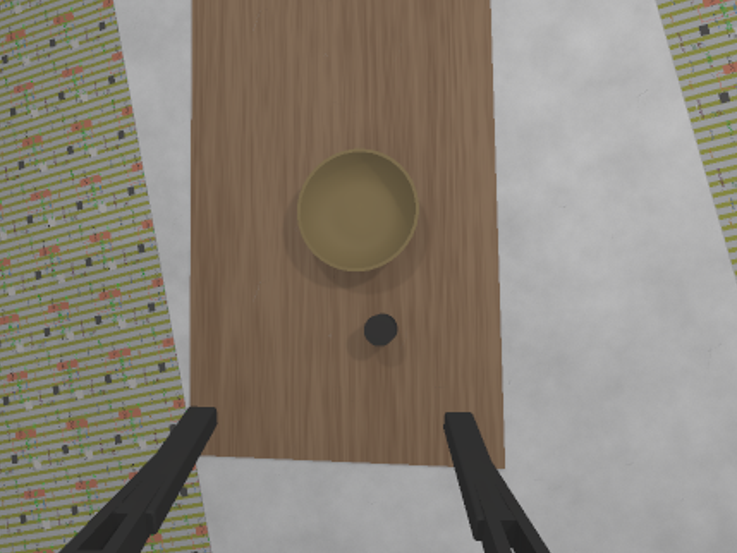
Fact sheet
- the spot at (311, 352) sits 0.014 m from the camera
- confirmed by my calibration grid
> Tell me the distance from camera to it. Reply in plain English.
Roughly 0.421 m. The 0.014 m figure must have the wrong number or unit.
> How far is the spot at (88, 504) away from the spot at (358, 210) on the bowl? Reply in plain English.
Approximately 1.608 m.
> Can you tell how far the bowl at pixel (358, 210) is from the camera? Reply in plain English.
0.415 m, roughly.
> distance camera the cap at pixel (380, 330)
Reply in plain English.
Looks like 0.385 m.
